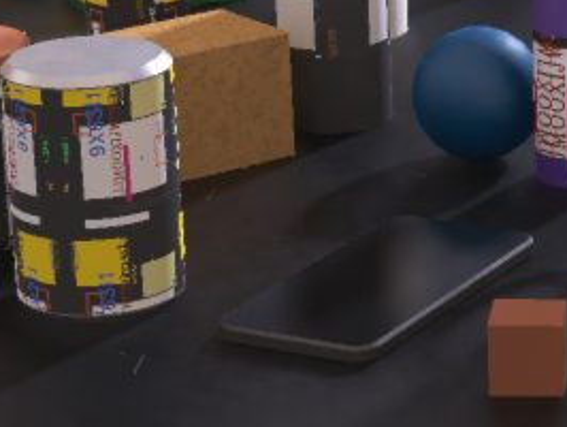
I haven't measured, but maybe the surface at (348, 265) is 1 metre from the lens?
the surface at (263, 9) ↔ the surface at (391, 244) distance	0.47 metres
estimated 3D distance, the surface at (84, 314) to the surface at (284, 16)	0.3 metres
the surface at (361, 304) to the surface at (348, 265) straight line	0.05 metres
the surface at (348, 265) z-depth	1.26 metres
